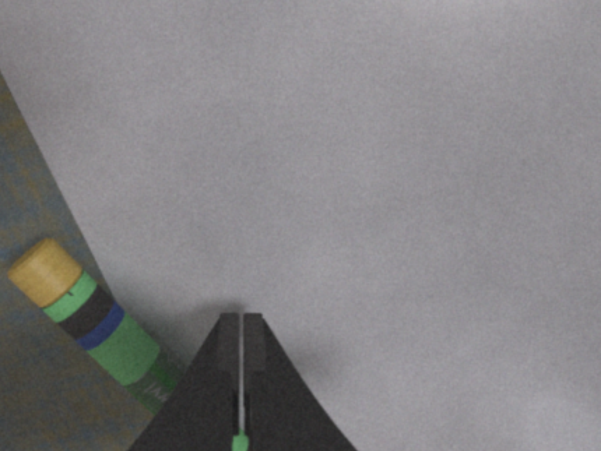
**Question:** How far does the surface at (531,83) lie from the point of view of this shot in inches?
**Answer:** Approximately 5.2 inches.

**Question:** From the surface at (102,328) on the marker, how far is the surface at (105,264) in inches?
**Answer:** That's roughly 0.7 inches.

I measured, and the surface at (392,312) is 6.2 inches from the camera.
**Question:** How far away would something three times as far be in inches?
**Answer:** That comes to 18.6 inches.

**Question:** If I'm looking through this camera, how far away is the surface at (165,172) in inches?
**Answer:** 5.1 inches.

